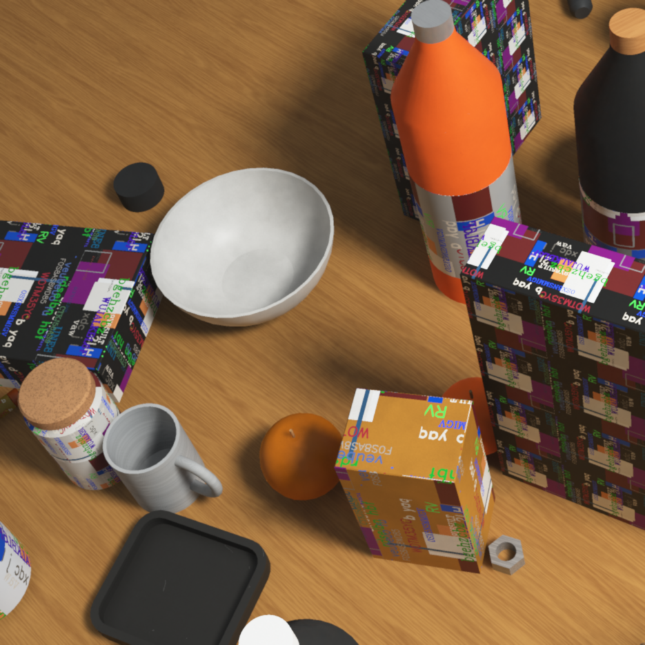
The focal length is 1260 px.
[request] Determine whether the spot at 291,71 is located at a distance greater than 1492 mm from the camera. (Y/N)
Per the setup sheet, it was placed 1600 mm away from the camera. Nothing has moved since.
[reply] Y
